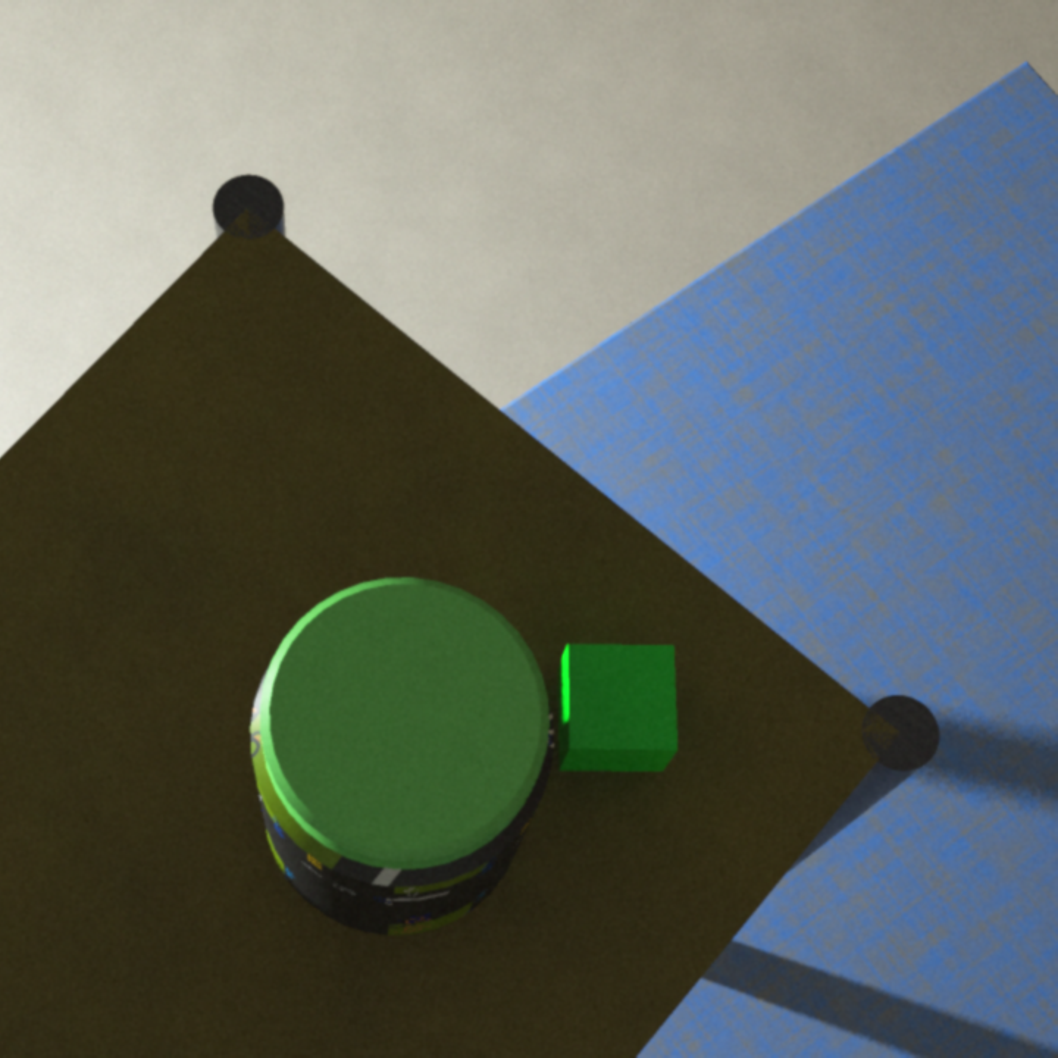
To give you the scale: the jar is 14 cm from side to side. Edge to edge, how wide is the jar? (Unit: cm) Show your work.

Real size ≈ 14.0 cm (from the question)
So the width is 14.0 cm.
